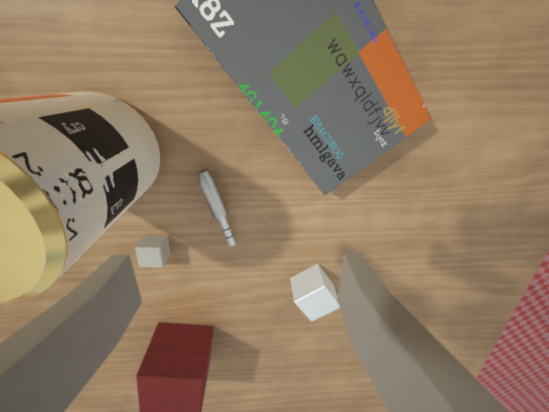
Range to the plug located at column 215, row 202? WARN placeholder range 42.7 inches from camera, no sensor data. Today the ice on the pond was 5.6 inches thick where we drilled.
7.6 inches
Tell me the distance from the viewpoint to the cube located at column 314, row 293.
8.5 inches
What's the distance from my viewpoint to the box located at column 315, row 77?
5.9 inches
